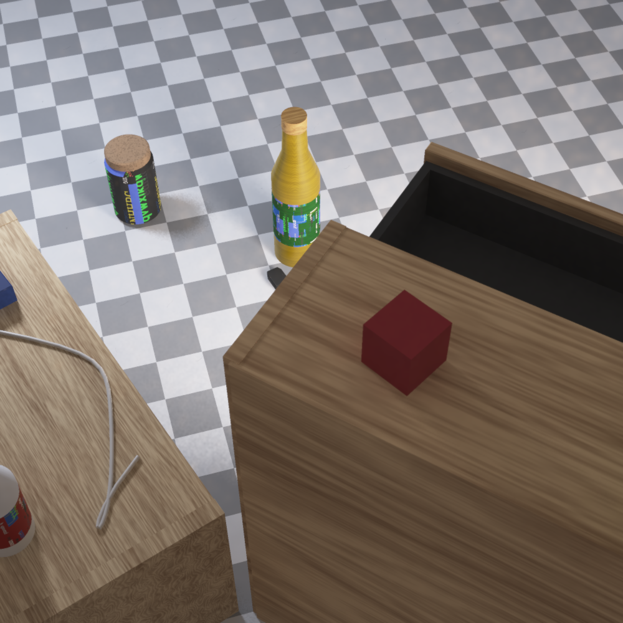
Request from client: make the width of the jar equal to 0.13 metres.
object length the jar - 0.12 metres
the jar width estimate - 0.06 metres
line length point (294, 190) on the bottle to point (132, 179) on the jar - 0.23 metres
